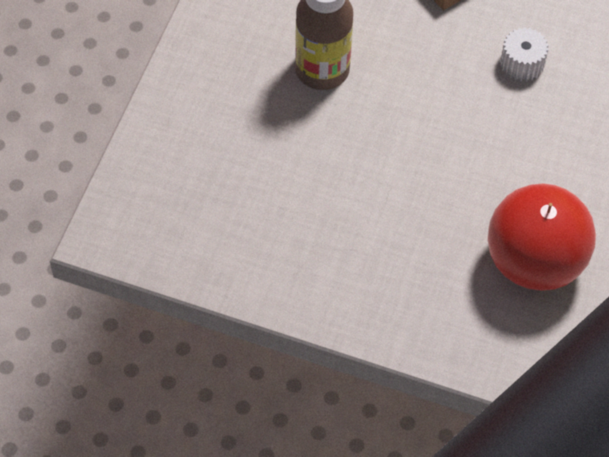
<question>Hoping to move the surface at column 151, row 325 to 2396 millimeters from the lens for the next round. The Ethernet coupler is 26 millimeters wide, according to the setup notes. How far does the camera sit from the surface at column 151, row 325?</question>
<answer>2041 millimeters.</answer>
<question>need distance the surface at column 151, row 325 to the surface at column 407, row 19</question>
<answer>802 millimeters.</answer>
